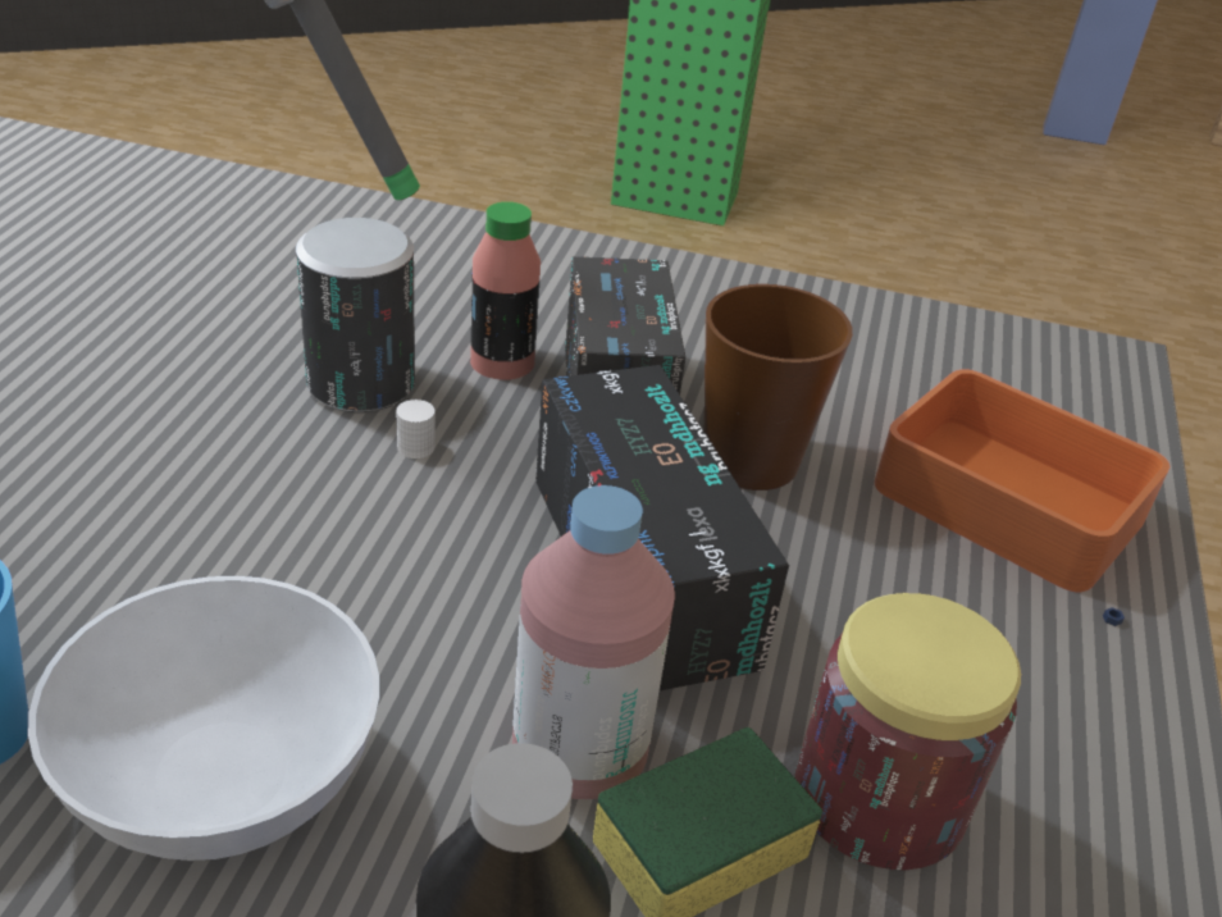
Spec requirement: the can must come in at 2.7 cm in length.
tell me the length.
Looks like 12.5 cm.
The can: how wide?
7.2 cm, roughly.
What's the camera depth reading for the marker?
Its depth is about 56.6 cm.
